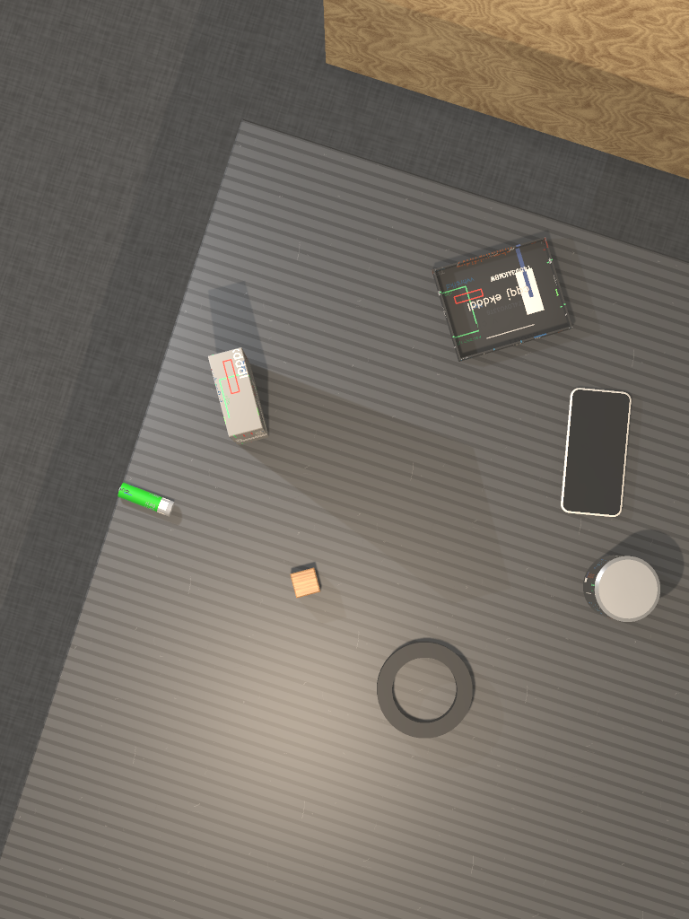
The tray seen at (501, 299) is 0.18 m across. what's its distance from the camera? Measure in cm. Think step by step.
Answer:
Actual size = 18.0 cm (given)
Endpoints: (445, 315), (558, 282)
Apparent size = √((558 − 445)² + (315 − 282)²) = 118 px
Focal length ≈ 1850 px
Distance from the camera = focal length × actual size / apparent size = 1850 × 18.0 / 118 = 282.2 cm
